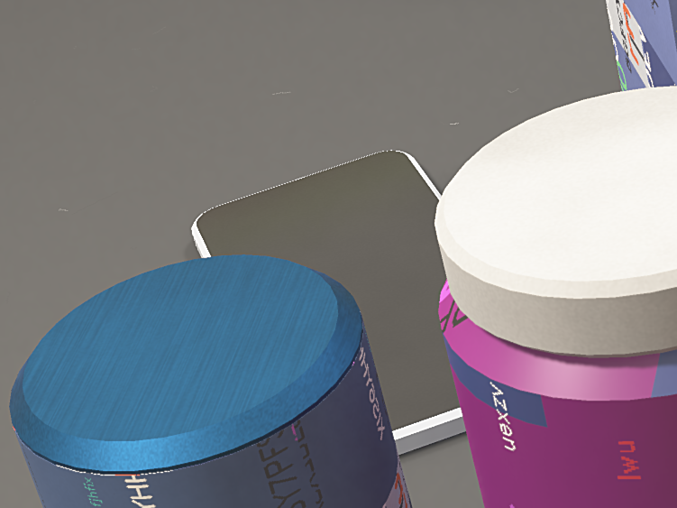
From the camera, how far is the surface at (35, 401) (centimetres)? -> The camera is 42.1 centimeters from the surface at (35, 401).
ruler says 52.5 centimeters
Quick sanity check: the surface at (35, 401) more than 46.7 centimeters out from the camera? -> yep
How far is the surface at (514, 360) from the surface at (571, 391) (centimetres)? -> It comes to 1.6 centimeters.
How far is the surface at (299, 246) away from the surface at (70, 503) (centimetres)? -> It comes to 31.9 centimeters.
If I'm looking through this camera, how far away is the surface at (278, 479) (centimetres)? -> 50.5 centimeters from the camera.
